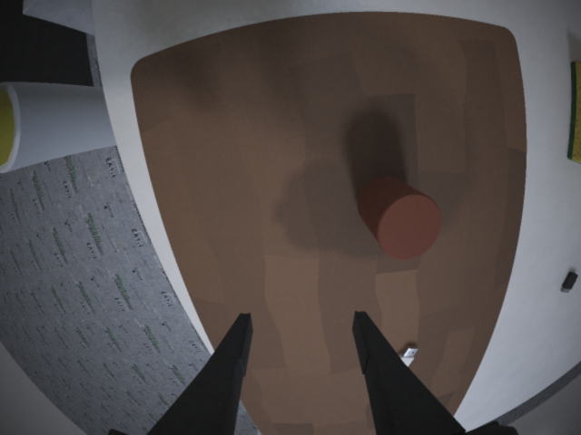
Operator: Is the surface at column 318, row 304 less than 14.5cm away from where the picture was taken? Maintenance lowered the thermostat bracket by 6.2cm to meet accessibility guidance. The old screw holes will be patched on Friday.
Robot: No
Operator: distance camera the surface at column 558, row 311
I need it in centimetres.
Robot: 22.8cm
